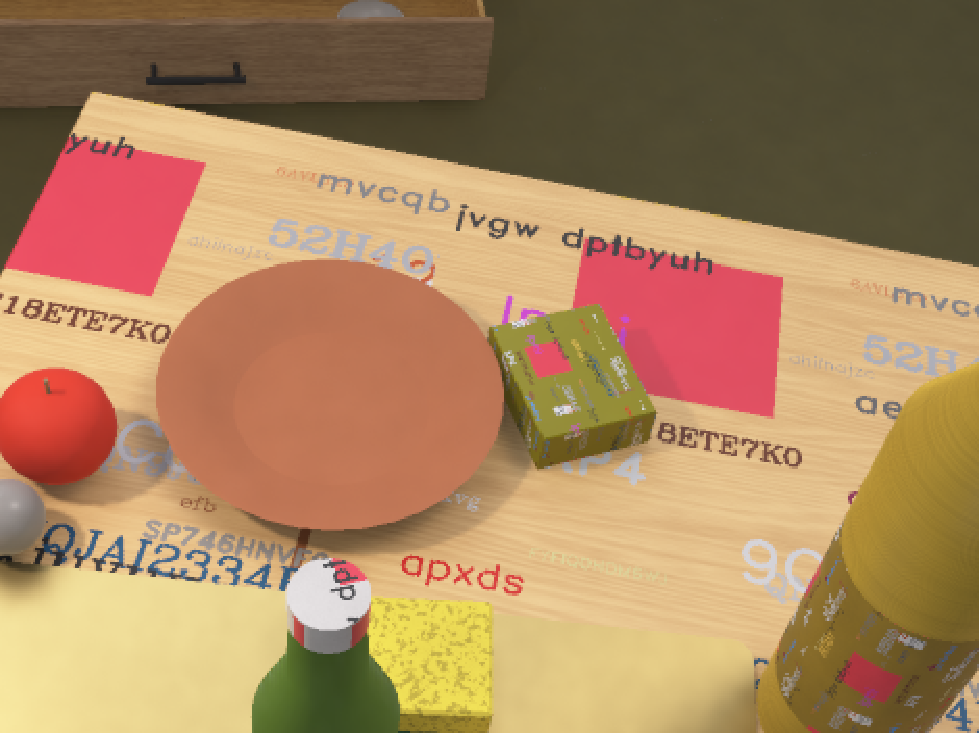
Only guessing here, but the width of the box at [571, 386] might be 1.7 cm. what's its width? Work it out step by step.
Distance from the camera ≈ 87.3 cm
Edge pixels: (508, 401), (630, 366)
Size in pixels = √((630 − 508)² + (401 − 366)²) = 127 px
Focal length ≈ 1500 px
True size = distance from the camera × size in pixels / focal length = 87.3 × 127 / 1500 = 7.4 cm
